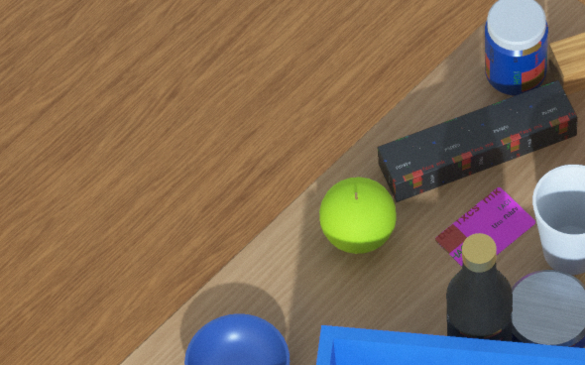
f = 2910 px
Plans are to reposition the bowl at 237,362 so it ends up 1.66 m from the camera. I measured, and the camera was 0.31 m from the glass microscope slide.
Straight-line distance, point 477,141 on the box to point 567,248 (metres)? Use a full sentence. The straight-line distance between point 477,141 on the box and point 567,248 is 0.16 m.
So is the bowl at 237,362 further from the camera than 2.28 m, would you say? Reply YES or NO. YES
